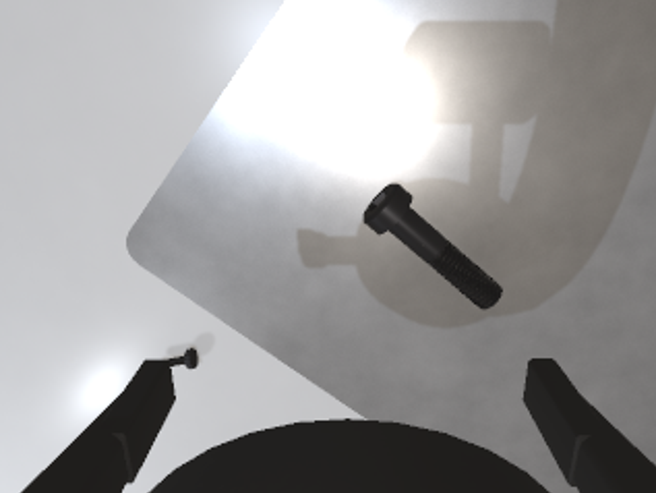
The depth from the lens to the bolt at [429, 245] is 27.2 centimetres.
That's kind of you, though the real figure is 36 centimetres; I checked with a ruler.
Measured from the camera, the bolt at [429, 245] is 36 centimetres away.
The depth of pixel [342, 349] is 44 centimetres.
